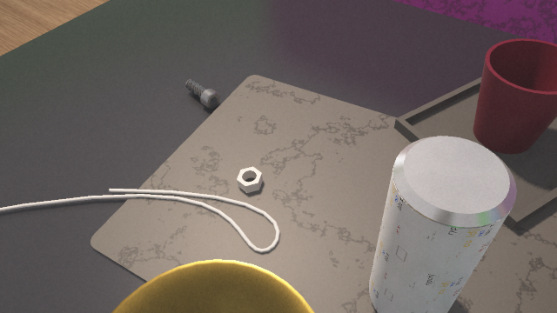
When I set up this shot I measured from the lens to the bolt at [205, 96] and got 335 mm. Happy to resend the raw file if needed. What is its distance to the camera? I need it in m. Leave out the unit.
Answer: 0.335
